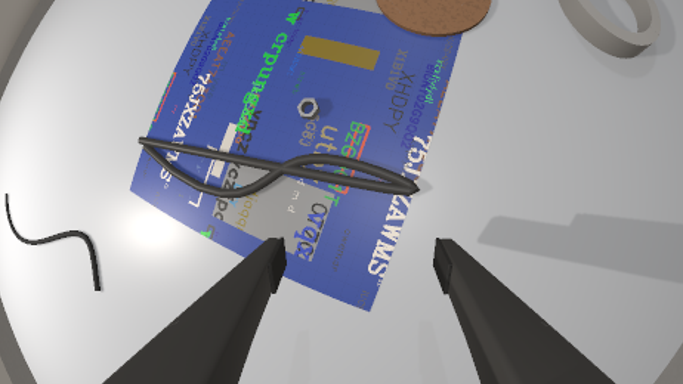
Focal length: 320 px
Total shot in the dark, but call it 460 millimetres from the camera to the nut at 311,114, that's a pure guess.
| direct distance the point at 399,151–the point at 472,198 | 55 millimetres |
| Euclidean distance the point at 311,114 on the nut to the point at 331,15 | 84 millimetres |
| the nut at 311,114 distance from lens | 202 millimetres |
